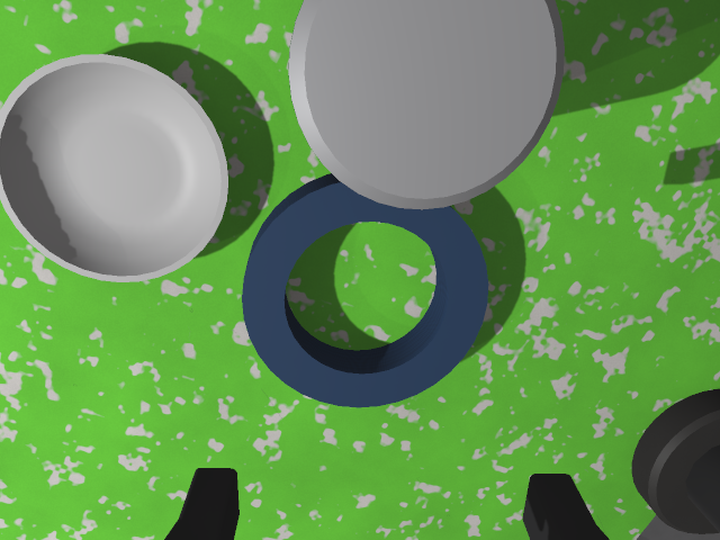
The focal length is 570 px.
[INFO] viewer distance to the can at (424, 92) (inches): 6
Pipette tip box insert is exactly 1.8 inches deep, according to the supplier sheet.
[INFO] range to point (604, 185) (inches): 11
